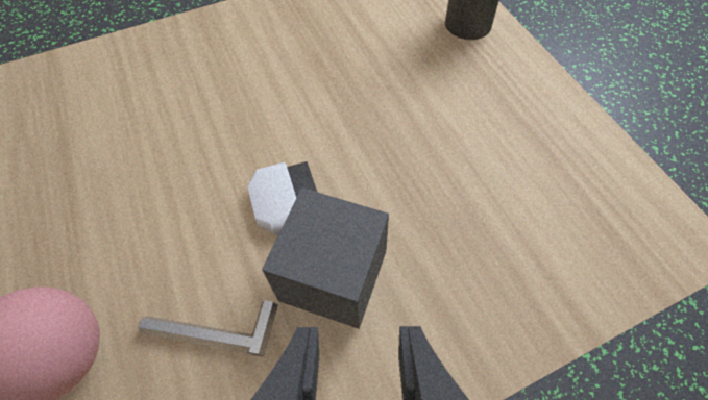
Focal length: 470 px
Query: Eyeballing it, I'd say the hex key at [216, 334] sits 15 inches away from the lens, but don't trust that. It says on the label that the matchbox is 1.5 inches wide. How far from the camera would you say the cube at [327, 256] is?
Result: roughly 6.9 inches
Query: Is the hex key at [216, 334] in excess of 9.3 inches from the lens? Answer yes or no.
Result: no
